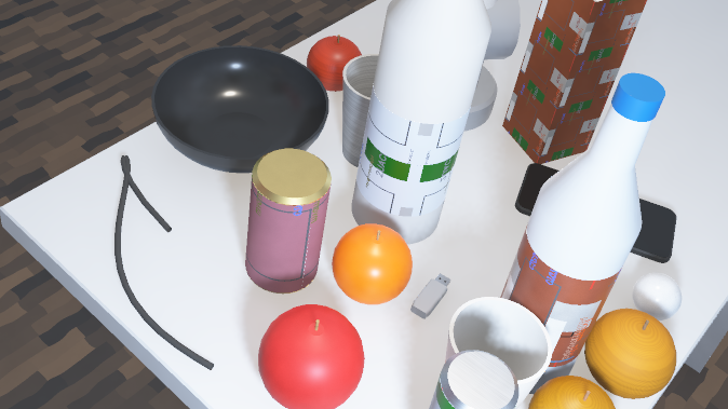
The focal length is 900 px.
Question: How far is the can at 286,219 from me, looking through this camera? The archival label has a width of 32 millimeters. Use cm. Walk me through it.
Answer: Actual span ≈ 6.3 cm
Edge pixels: (249, 218), (324, 224)
Span in pixels = sqrt((324 - 249)^2 + (224 - 218)^2) = 75 px
Depth = focal length * actual span / span in pixels = 900 * 6.3 / 75 = 75.6 cm
